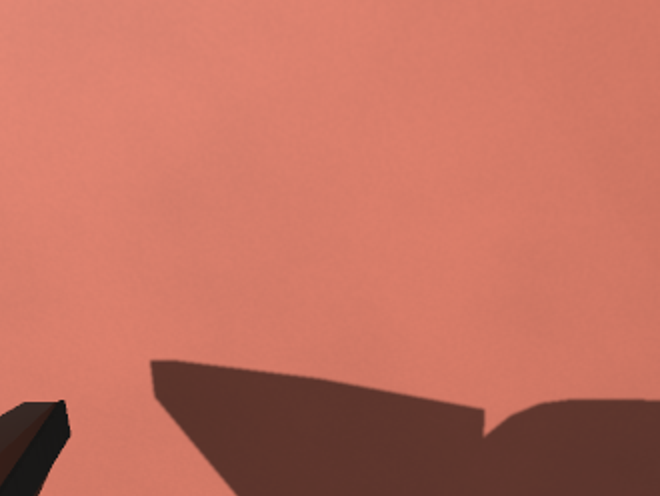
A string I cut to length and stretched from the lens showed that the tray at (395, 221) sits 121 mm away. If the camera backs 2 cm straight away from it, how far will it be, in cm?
14.1
